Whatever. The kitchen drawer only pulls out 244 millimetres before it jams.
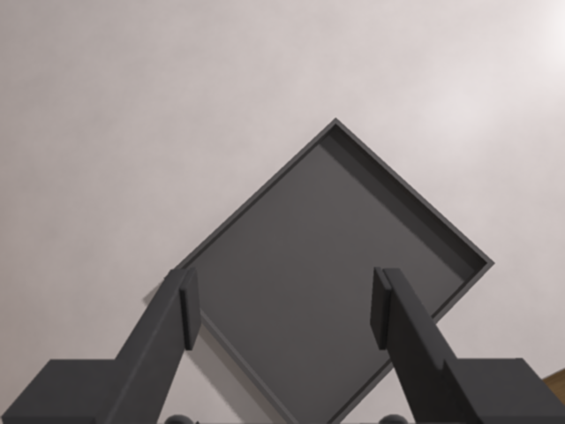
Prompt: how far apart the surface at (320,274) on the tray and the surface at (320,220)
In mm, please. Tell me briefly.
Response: Approximately 64 millimetres.

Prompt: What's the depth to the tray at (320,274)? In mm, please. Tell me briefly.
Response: Somewhere near 449 millimetres.

